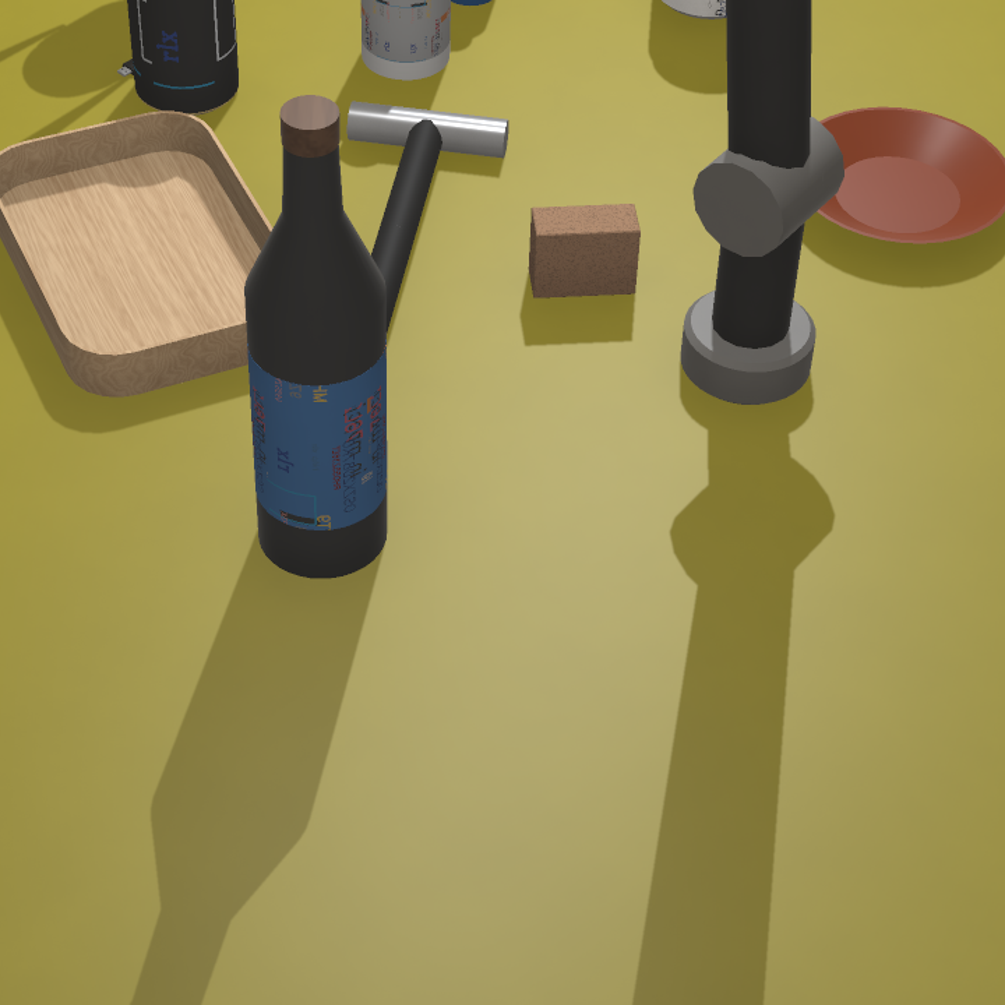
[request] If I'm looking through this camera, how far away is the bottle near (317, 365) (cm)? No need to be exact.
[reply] 131 cm
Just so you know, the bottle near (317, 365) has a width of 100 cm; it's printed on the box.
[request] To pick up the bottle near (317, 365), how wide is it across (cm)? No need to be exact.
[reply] Roughly 7 cm. The 100 cm figure must have the wrong number or unit.
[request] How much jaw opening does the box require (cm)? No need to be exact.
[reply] 7 cm
